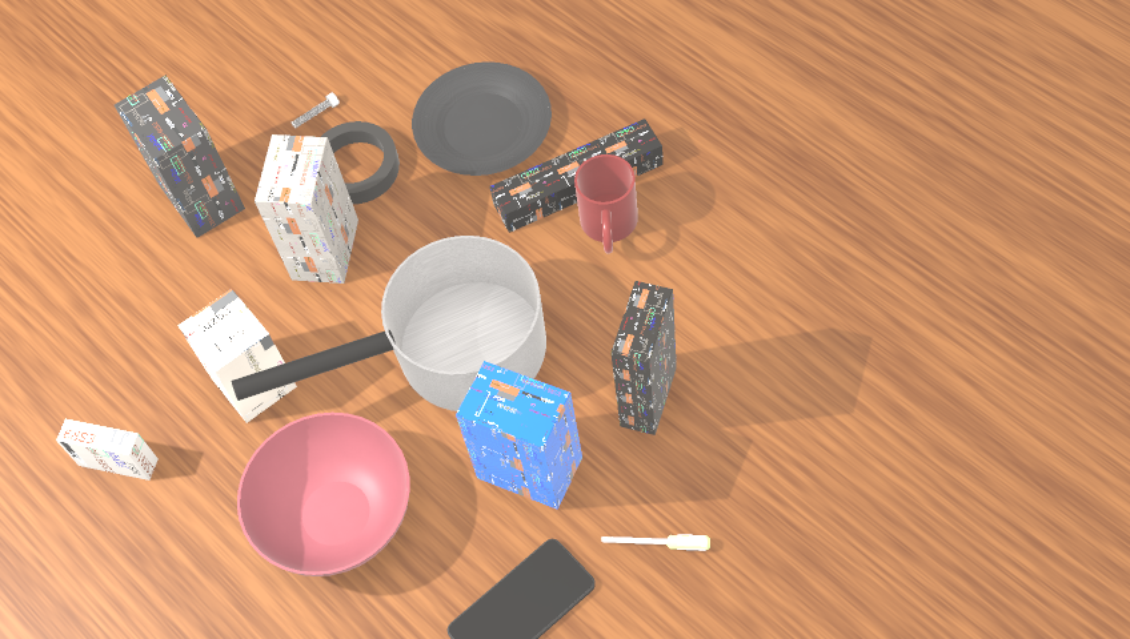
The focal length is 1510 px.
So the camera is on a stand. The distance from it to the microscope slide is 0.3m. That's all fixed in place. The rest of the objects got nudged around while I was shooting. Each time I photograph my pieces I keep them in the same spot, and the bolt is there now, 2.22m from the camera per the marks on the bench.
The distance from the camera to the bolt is 2.22m.
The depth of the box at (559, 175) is 2.08m.
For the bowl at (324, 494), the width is 0.21m.
